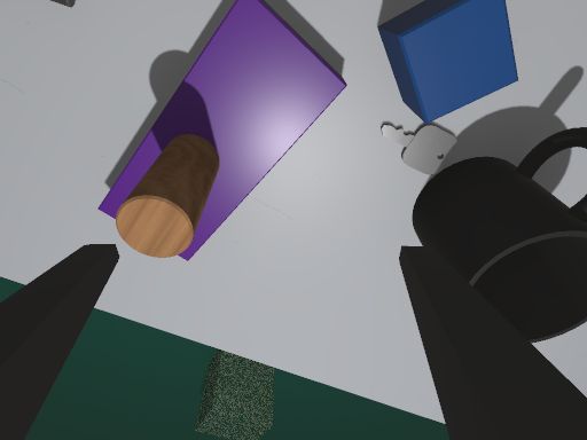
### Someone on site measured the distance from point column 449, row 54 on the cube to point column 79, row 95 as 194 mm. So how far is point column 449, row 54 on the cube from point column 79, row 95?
194 mm

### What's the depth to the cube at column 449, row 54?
around 153 mm

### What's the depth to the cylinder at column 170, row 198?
around 136 mm

